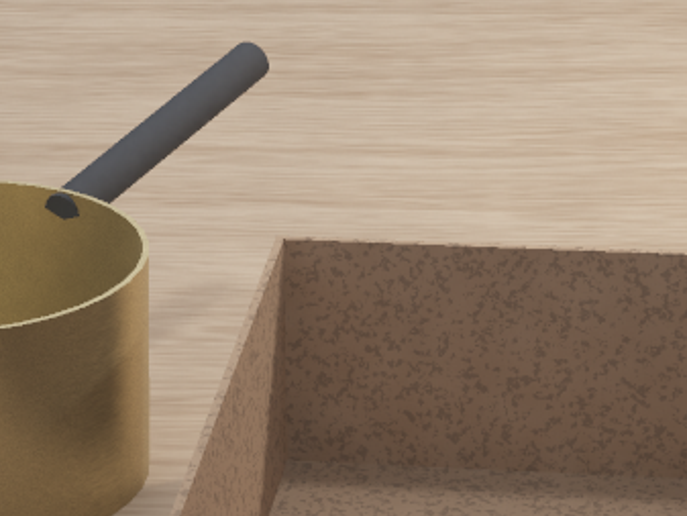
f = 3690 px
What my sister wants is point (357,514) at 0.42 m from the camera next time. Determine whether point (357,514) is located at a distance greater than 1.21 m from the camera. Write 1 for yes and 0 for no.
1
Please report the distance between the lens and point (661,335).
1.76 m
